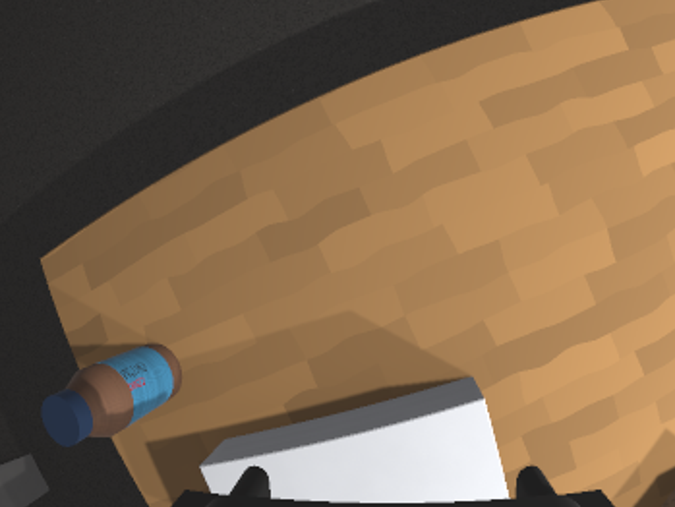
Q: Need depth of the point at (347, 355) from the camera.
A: 30 cm.
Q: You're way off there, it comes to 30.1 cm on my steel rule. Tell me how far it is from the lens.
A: 30.1 cm.
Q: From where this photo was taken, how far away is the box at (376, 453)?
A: 24.9 cm.
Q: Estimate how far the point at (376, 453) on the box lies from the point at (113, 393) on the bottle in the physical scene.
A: 16.1 cm.
